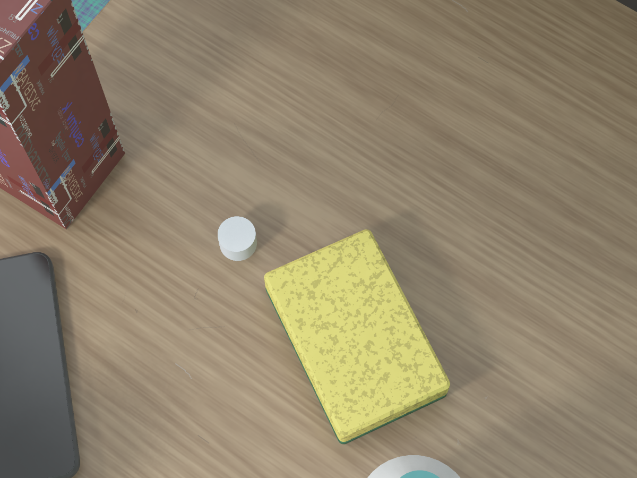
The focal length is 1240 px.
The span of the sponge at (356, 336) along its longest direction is 115 millimetres.
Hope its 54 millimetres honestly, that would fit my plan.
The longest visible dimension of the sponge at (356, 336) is 115 millimetres.
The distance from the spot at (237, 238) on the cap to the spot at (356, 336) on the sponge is 100 millimetres.
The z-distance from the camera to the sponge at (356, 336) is 754 millimetres.
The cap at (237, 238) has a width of 24 millimetres.
